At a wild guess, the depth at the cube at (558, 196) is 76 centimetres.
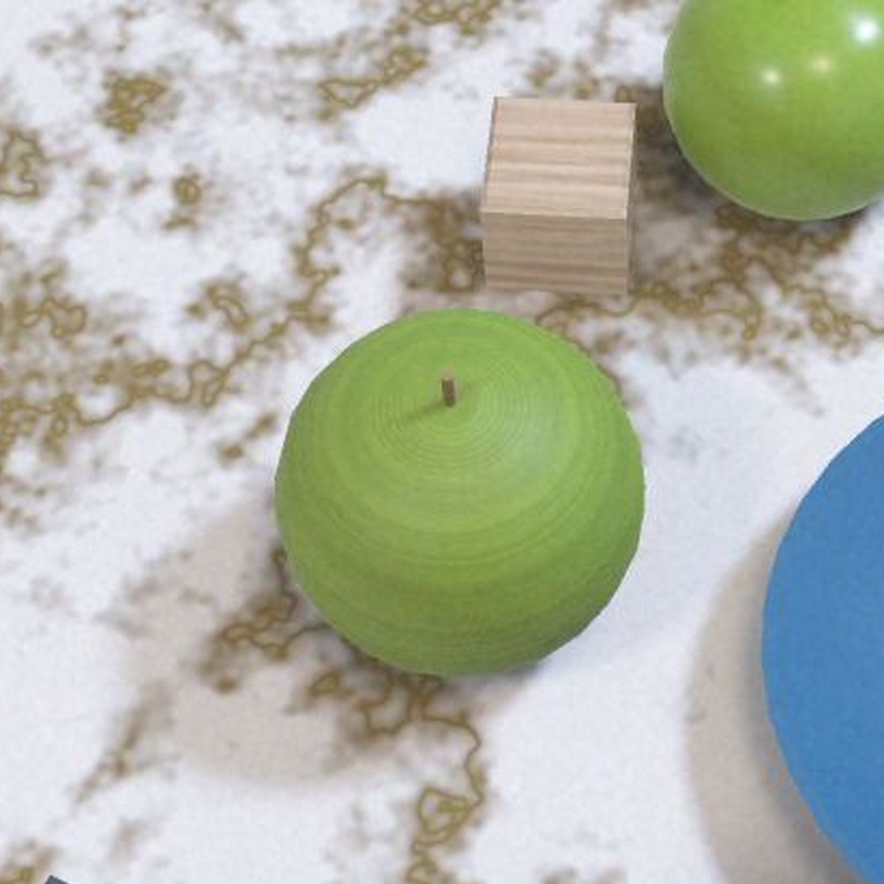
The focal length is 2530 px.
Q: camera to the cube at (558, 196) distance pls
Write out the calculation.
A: True size ≈ 3.6 cm
Opposite edges: (483, 191), (633, 199)
Size in the image = √((633 - 483)² + (199 - 191)²) = 150 px
Distance from the camera = focal length · true size / size in the image = 2530 · 3.6 / 150 = 60.7 cm
